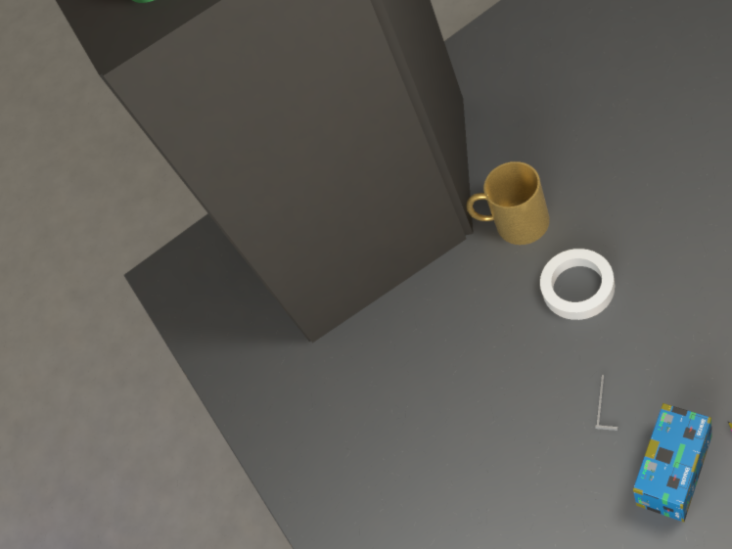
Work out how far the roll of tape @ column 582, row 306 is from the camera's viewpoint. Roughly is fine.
145 centimeters

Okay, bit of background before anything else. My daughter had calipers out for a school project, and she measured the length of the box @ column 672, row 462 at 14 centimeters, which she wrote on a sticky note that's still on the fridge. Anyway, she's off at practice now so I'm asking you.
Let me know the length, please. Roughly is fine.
14 centimeters

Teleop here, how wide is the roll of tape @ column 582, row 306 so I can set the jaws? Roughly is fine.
11 centimeters

